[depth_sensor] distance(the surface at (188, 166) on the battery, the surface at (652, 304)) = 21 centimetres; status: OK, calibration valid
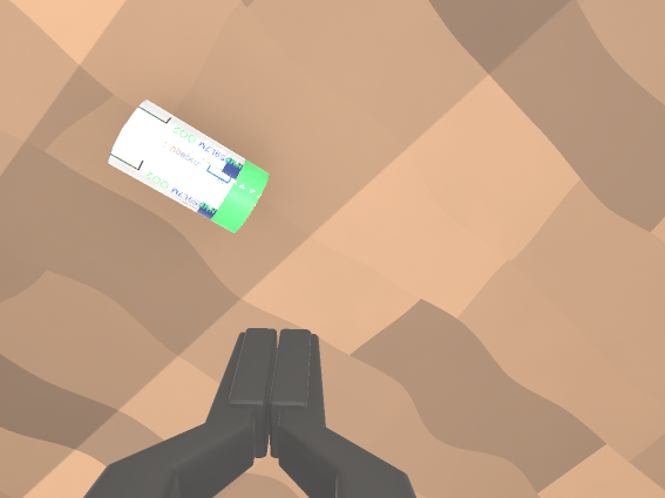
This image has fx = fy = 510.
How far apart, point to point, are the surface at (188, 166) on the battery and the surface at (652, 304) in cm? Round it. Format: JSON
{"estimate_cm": 21}
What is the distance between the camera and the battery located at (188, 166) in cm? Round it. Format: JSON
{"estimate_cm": 17}
